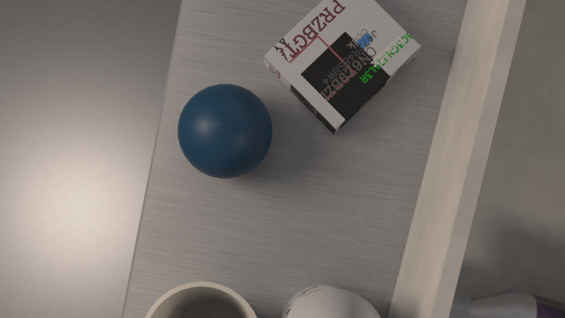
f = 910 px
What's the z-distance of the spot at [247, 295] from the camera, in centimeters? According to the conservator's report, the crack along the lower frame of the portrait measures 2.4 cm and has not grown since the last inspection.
66.2cm.
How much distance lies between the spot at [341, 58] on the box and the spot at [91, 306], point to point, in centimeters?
81.8cm.
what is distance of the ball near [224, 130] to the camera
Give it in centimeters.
60.8cm.
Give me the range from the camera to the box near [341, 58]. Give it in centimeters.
65.4cm.
